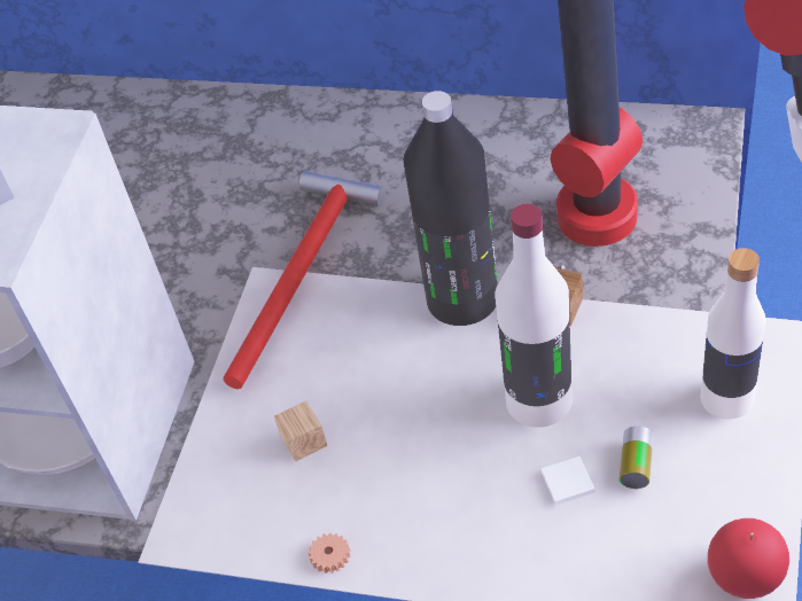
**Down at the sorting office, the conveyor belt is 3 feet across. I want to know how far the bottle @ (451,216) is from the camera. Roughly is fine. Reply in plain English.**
It's about 5 feet away.

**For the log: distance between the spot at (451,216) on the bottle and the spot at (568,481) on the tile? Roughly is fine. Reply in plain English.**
~1 foot

